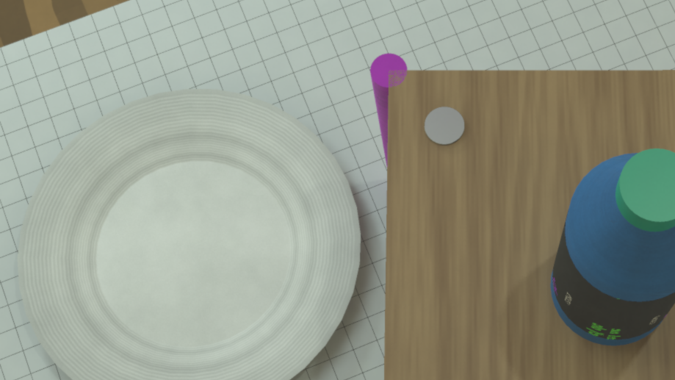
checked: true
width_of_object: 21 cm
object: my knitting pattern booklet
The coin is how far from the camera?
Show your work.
Real size ≈ 2.1 cm
Endpoints: (424, 126), (464, 126)
Size in pixels = 464 − 424 = 40 px
Focal length ≈ 1230 px
Distance = focal length × real size / size in pixels = 1230 × 2.1 / 40 = 64.6 cm
